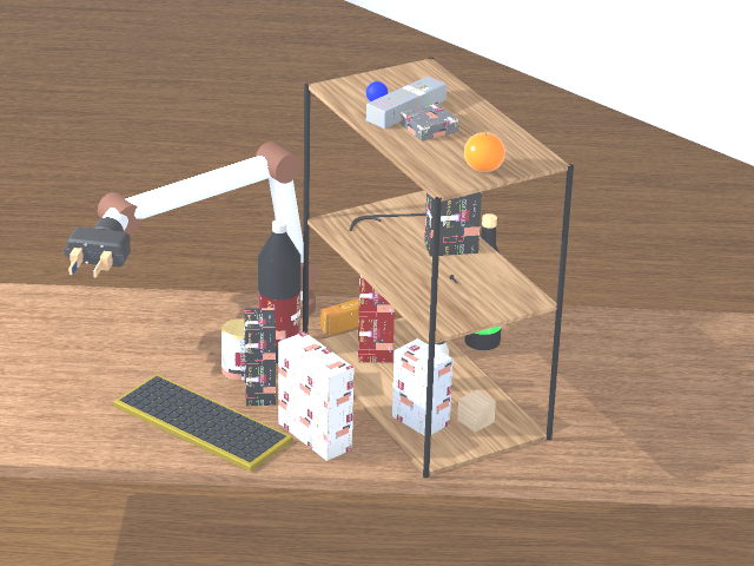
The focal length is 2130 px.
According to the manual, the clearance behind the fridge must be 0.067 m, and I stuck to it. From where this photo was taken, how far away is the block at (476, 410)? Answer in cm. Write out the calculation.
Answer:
True size: about 7.0 cm
Edges: (459, 409), (494, 412)
Size in the image = sqrt((494 - 459)^2 + (412 - 409)^2) = 35 px
Distance from the camera = focal length * true size / size in the image = 2130 * 7.0 / 35 = 426.0 cm
